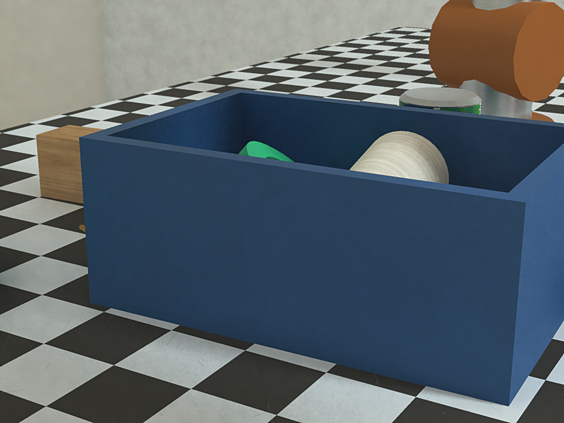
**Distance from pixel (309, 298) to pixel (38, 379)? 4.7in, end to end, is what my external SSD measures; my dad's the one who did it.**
~6.6in

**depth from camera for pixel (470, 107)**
~29.3in

